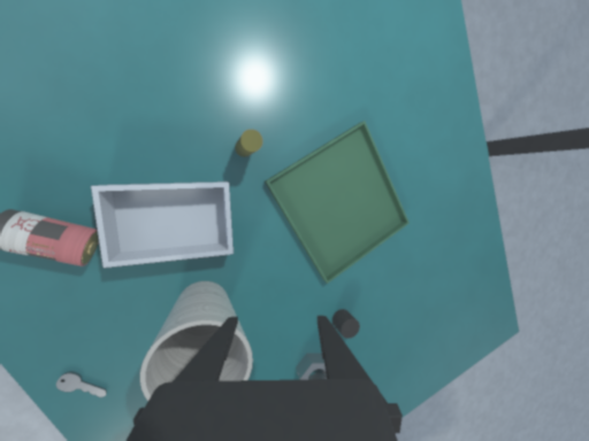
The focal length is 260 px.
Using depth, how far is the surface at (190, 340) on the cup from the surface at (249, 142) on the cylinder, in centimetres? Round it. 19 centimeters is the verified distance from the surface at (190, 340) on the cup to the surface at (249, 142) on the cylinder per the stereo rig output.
19 centimeters
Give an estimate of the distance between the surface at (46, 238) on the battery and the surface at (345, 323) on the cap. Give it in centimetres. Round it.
approximately 29 centimeters
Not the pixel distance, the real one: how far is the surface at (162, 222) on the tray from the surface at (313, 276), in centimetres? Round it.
approximately 17 centimeters
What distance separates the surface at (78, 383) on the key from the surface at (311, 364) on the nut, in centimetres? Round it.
approximately 23 centimeters
